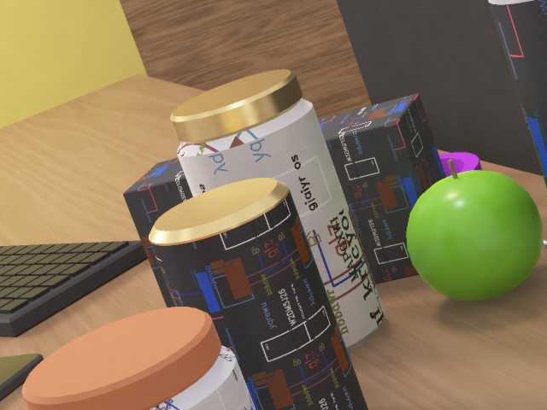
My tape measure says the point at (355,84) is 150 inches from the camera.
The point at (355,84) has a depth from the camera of 150 inches.
